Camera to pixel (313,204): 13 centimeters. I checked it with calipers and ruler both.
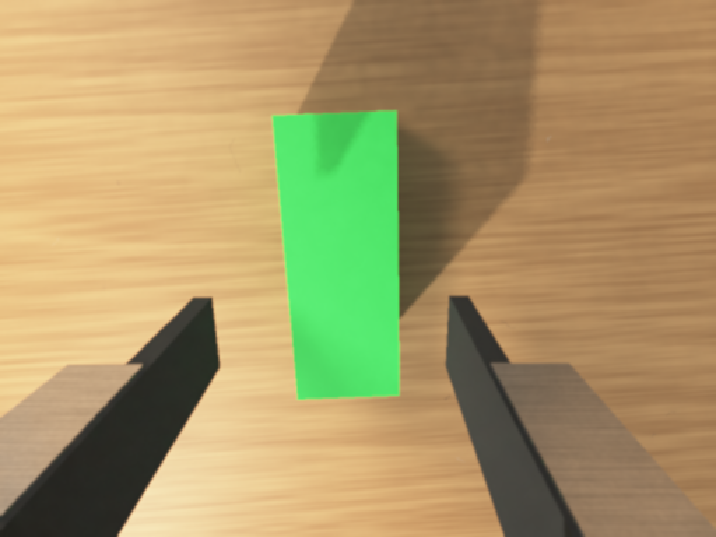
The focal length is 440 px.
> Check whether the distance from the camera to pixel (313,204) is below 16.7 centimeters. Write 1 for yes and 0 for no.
1
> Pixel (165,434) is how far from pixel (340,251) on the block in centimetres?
7
